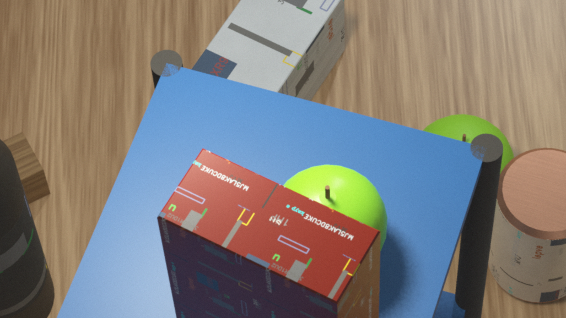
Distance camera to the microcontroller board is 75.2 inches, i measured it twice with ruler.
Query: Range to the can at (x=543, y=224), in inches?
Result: 51.7 inches.
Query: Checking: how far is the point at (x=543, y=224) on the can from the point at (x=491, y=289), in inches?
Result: 4.5 inches.
